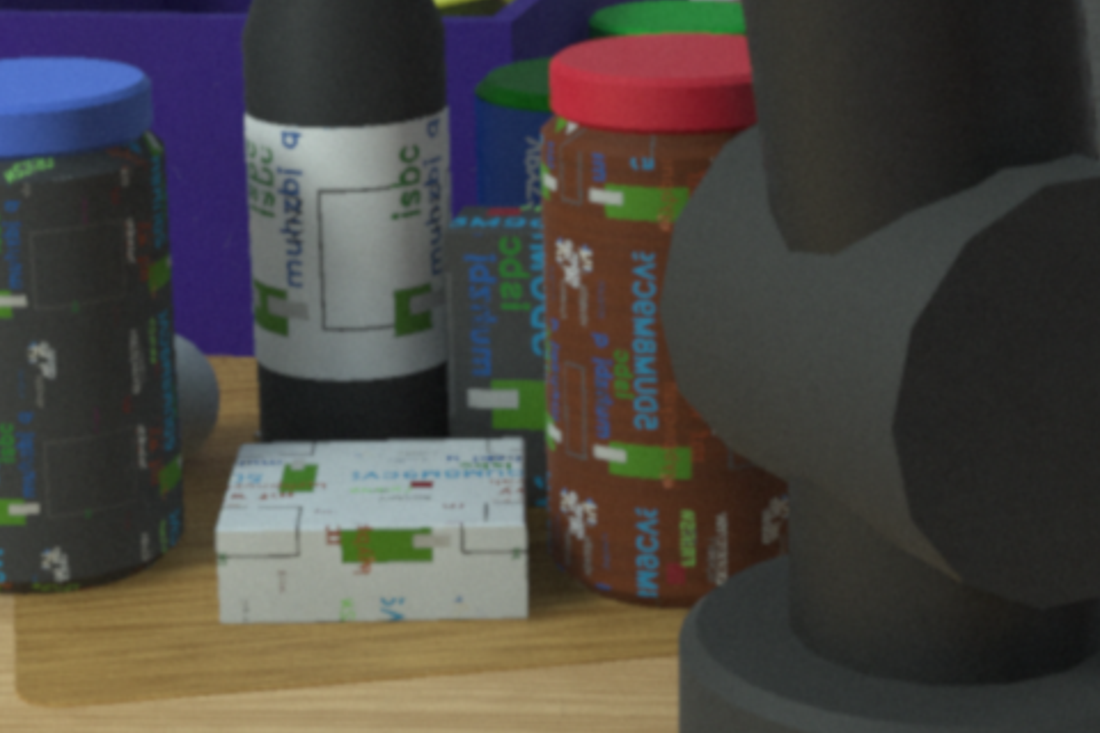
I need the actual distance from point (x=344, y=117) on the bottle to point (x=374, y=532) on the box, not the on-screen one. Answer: 130 mm.
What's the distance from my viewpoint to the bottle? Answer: 837 mm.
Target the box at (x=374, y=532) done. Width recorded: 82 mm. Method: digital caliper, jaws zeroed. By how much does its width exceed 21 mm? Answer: 61 mm.
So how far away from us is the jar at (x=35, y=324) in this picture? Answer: 784 mm.
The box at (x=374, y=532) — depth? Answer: 776 mm.
